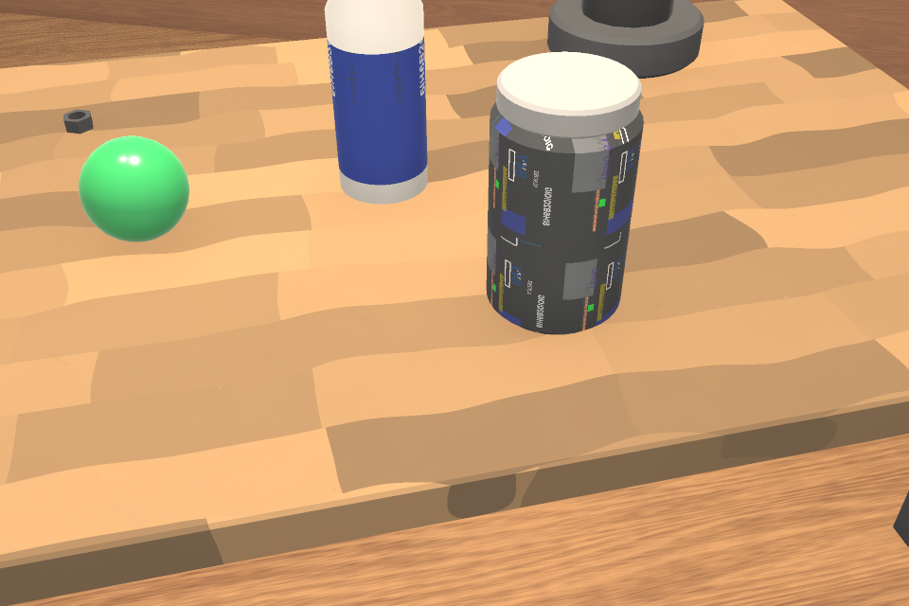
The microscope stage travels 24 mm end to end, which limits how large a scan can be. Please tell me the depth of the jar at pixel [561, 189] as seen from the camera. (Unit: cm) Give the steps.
Real size ≈ 7.5 cm
Edges: (489, 191), (633, 195)
Size in pixels = √((633 − 489)² + (195 − 191)²) = 144 px
Focal length ≈ 940 px
Distance = focal length × real size / size in pixels = 940 × 7.5 / 144 = 49.0 cm
